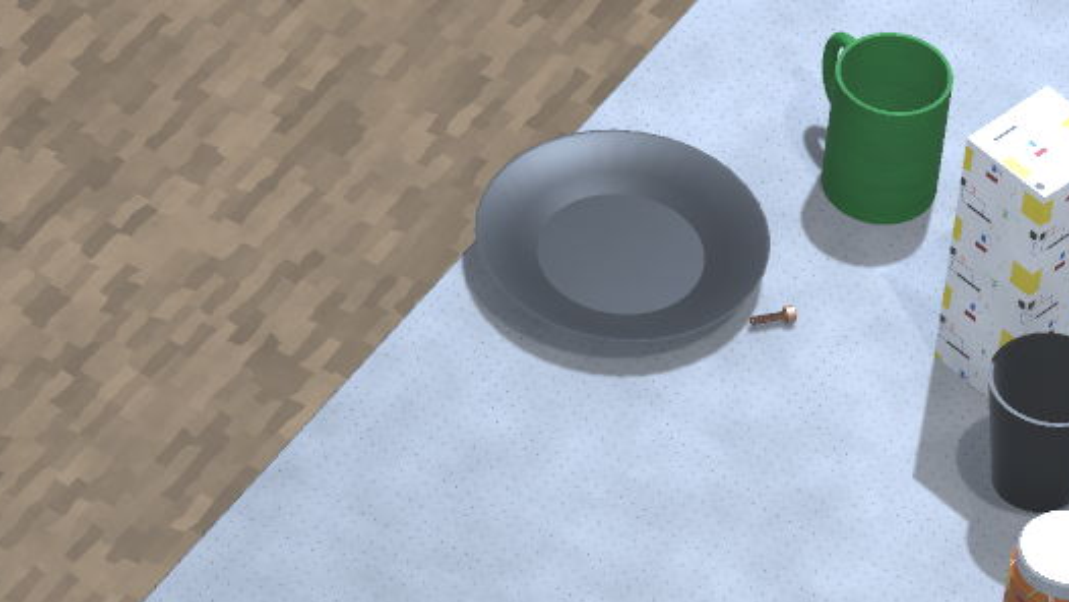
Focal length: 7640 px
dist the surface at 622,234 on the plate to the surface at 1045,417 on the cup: 32 cm
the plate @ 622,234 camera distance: 504 cm
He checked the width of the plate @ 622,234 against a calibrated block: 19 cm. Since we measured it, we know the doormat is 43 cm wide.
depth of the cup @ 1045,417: 487 cm
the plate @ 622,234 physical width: 19 cm
